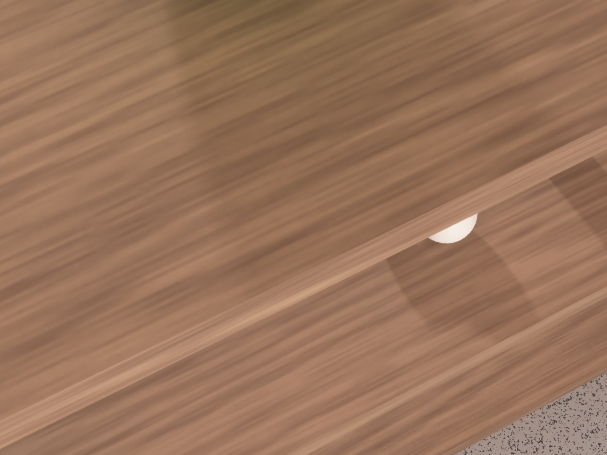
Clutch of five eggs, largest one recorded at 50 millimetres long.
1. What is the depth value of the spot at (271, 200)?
288 millimetres.
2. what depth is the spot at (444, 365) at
438 millimetres.
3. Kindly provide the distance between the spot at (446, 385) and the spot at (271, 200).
326 millimetres.
